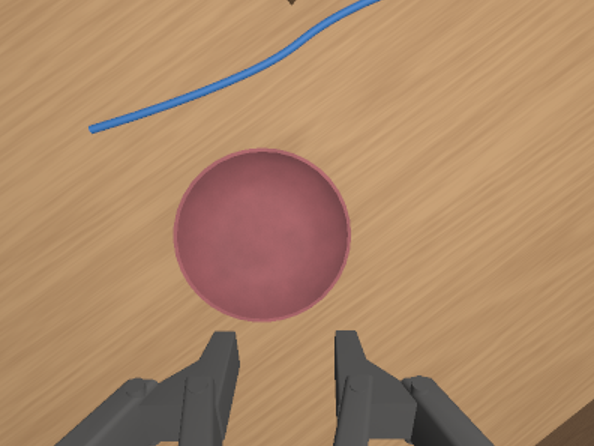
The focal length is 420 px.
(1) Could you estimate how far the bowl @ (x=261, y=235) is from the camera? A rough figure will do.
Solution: approximately 39 cm
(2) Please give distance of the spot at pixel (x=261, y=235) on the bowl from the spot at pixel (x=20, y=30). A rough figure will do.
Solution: approximately 25 cm
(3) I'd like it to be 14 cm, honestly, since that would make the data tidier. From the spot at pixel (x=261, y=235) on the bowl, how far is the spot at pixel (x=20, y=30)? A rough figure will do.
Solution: approximately 25 cm
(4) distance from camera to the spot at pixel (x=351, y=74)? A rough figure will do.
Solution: approximately 38 cm
